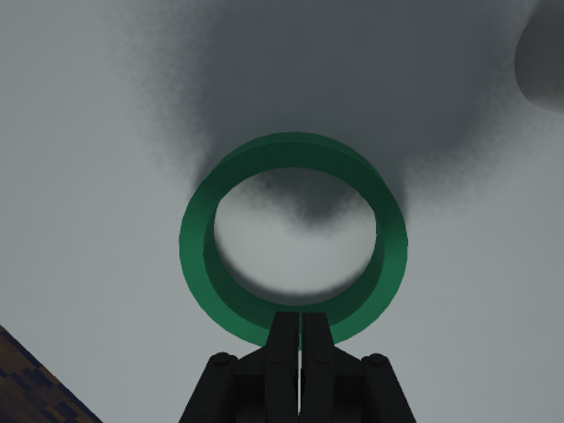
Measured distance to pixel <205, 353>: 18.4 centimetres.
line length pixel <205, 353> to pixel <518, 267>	13 centimetres
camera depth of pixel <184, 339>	18.2 centimetres
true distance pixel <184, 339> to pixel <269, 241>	5.6 centimetres
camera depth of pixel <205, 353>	18.4 centimetres
